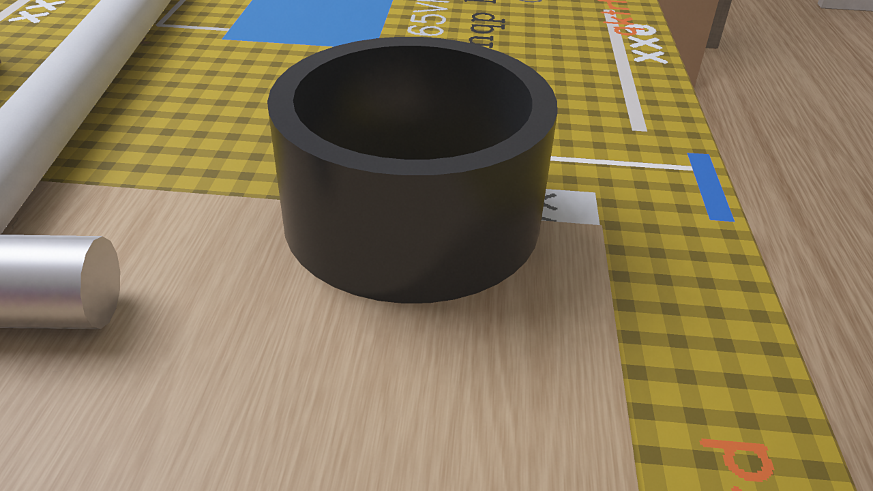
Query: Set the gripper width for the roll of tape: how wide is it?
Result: 8.4 centimeters.
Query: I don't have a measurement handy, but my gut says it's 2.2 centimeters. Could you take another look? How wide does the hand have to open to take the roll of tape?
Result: 8.4 centimeters.
